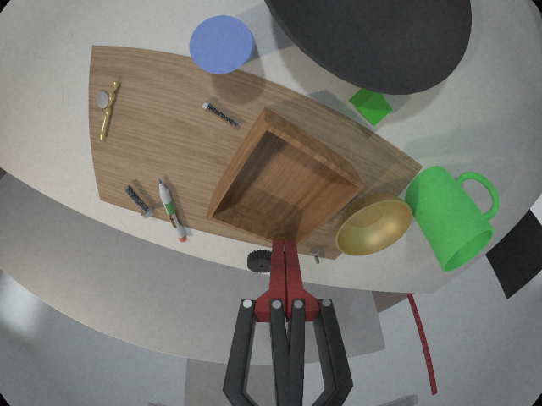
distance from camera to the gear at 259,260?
It's about 12 inches away.
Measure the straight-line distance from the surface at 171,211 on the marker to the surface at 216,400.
About 49 inches.
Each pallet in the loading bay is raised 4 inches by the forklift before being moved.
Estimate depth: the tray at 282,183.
The depth is 9 inches.
